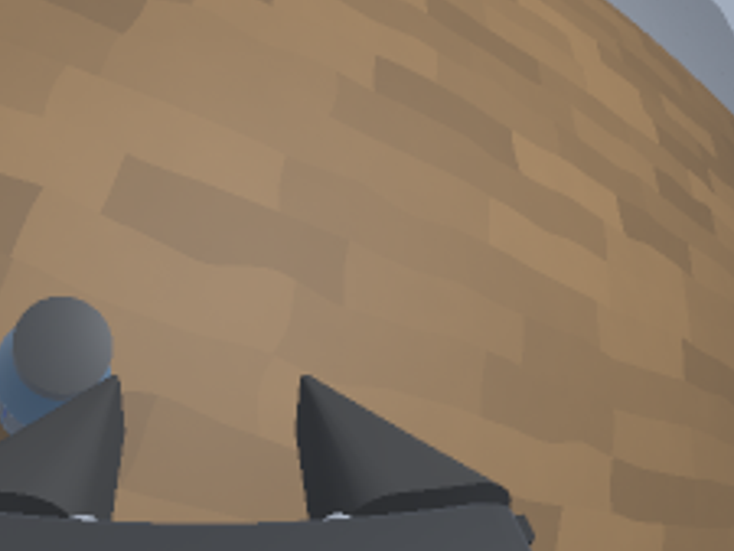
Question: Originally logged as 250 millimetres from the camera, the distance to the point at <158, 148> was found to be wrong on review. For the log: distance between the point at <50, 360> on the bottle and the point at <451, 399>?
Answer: 291 millimetres

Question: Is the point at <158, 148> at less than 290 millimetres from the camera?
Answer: No

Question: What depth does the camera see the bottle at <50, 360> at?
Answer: 152 millimetres

